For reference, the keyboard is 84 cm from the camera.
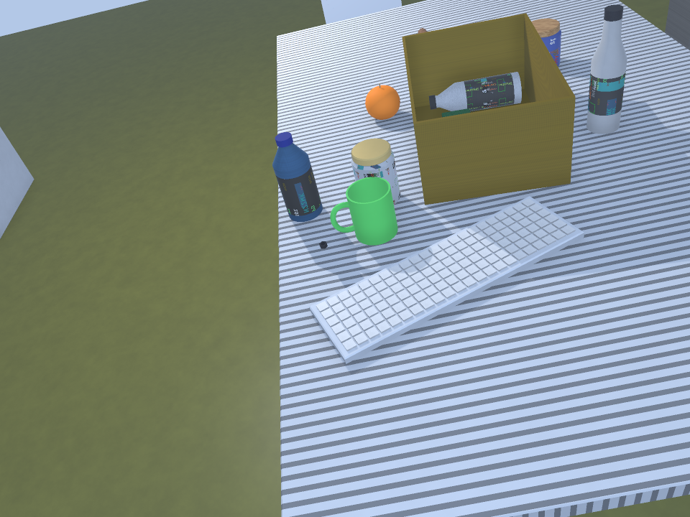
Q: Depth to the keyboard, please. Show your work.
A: Depth = 84.0 cm (from the question)
Answer: 84.0 cm
